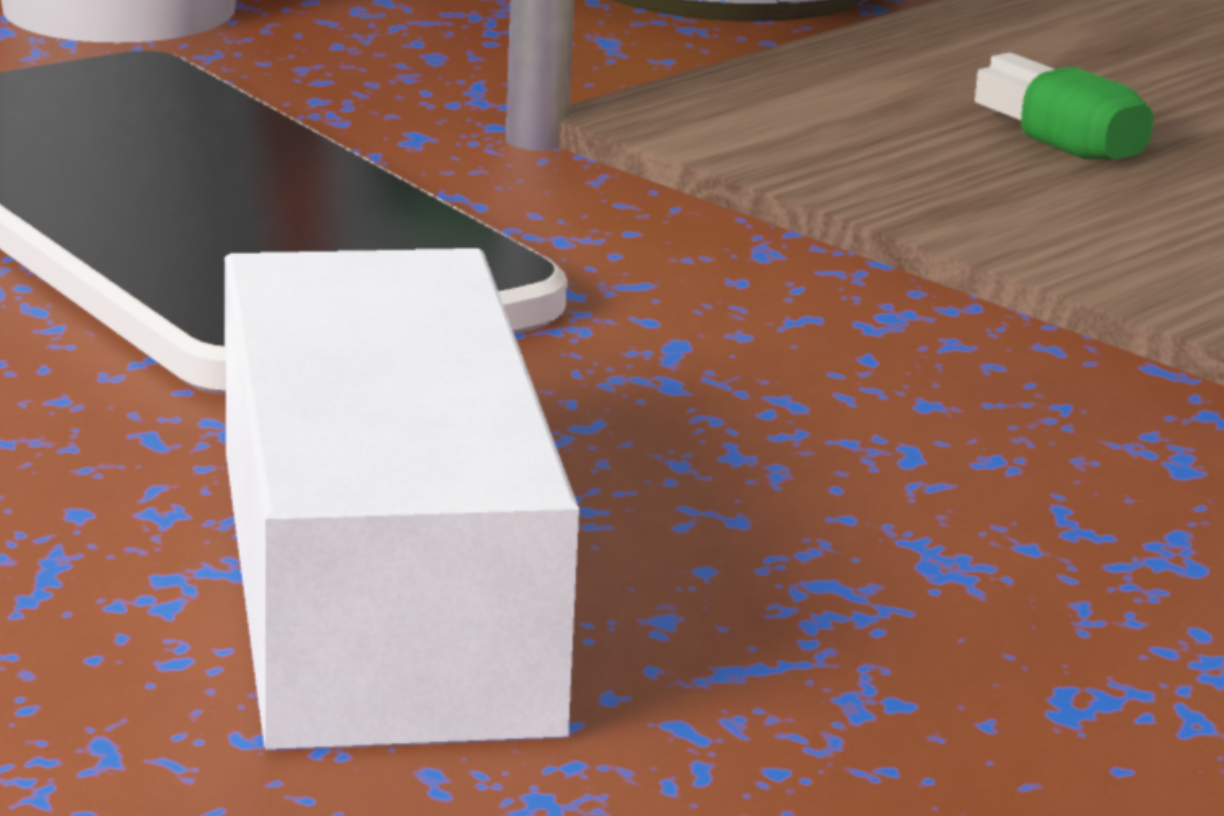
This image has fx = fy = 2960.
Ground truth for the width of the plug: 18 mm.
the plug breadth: 18 mm.
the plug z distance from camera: 640 mm.
